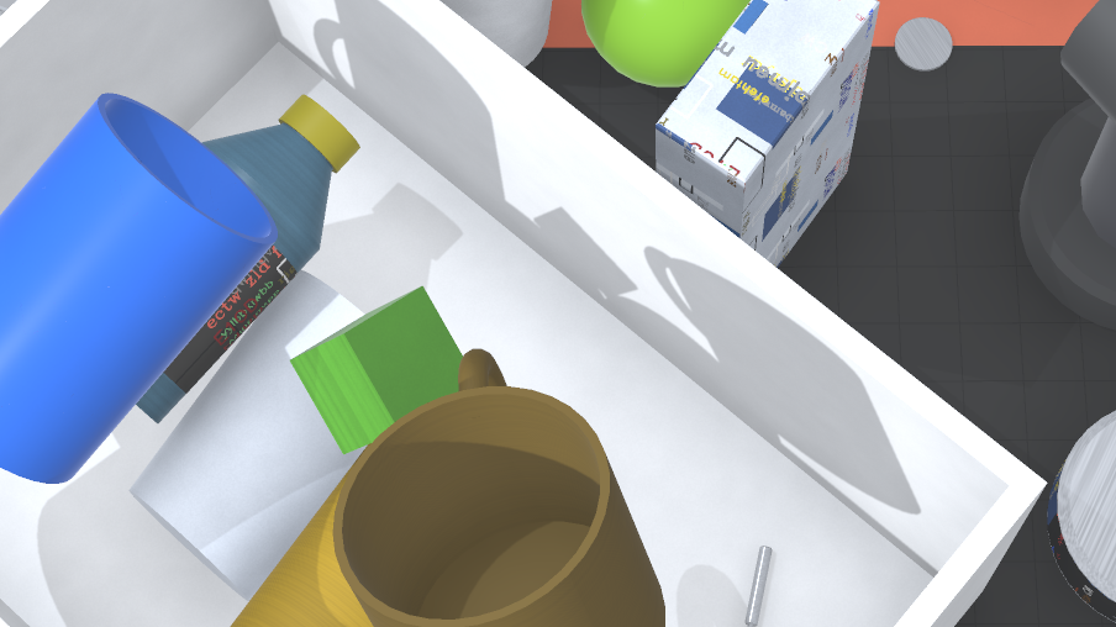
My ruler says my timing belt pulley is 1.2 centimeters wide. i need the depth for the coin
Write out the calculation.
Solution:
True size ≈ 2.4 cm
Edge pixels: (898, 31), (948, 56)
Size in the image = √((948 − 898)² + (56 − 31)²) = 56 px
Focal length ≈ 2390 px
Depth = focal length × true size ÷ size in the image = 2390 × 2.4 ÷ 56 = 102.4 cm
